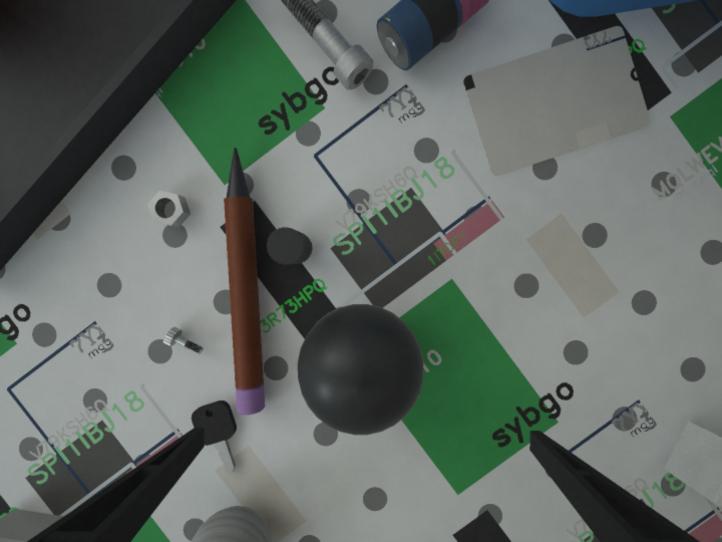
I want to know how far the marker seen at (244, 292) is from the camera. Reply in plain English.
Looks like 17.7cm.
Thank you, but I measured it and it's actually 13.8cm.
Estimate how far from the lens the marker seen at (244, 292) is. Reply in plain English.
That's 13.8cm.
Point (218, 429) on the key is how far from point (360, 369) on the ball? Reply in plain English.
It comes to 8.1cm.
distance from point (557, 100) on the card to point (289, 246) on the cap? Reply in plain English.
Straight line: 12.2cm.
